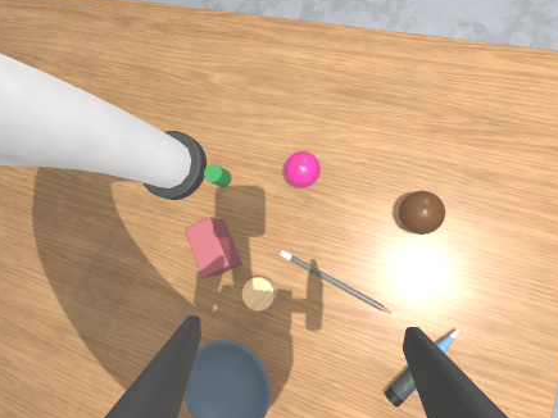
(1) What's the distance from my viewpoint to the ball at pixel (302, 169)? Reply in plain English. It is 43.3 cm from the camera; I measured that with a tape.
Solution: 43.3 cm, as you mentioned.
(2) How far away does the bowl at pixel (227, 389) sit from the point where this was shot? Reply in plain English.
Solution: 46.4 cm.
